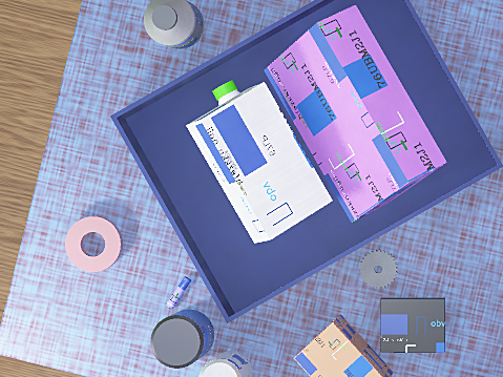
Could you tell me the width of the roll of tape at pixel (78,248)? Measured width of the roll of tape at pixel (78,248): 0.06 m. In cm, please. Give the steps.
Physical size ≈ 6.0 cm (from the question)
Answer: 6.0 cm
